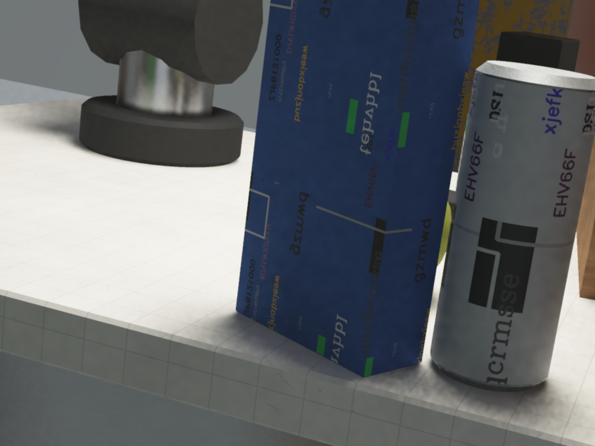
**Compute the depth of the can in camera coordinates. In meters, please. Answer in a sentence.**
In camera coordinates, the can has a depth of 0.402 m.

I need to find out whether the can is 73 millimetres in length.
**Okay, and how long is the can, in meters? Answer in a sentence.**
The overall length of the can works out to 0.135 m.

